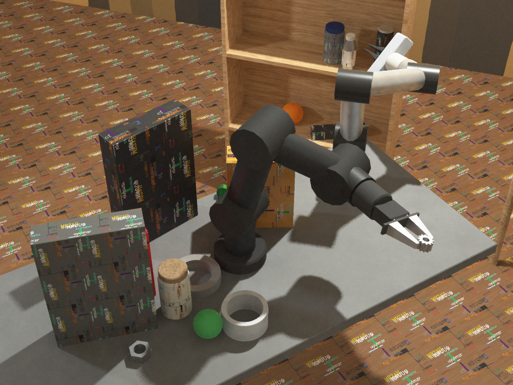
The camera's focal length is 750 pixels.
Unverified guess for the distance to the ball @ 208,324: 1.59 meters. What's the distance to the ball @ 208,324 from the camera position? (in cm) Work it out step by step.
Real span ≈ 5.8 cm
Edges: (193, 323), (222, 323)
Apparent span = 222 − 193 = 29 px
Distance = focal length × real span / apparent span = 750 × 5.8 / 29 = 150.0 cm
